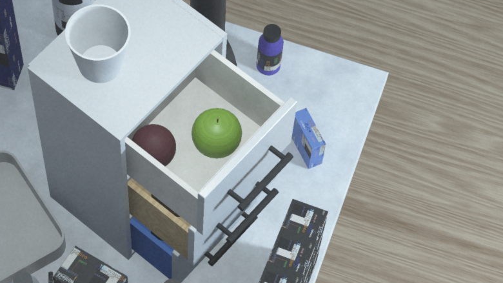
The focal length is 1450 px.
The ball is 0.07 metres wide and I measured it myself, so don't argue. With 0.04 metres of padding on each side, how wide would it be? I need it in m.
0.15 metres
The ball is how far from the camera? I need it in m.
2.41 metres
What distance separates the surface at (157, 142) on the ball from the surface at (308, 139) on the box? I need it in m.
0.46 metres
